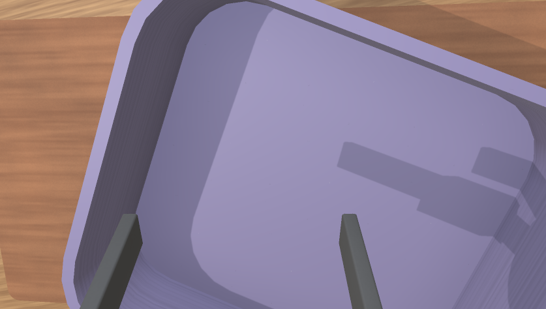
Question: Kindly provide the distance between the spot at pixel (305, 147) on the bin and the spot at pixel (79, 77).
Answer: 154 mm

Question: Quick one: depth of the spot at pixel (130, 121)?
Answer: 227 mm

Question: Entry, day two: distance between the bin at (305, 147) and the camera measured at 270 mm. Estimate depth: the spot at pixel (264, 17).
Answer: 255 mm

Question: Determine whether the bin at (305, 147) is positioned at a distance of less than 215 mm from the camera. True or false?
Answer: False

